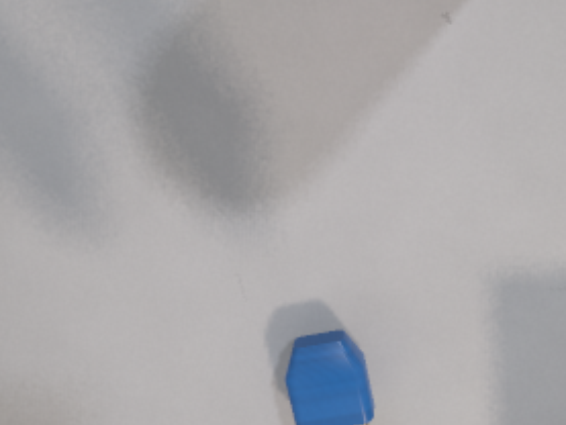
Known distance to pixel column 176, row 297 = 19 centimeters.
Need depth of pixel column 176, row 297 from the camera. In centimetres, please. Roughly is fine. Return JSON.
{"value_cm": 19}

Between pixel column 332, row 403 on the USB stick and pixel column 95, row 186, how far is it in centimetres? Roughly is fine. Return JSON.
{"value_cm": 7}

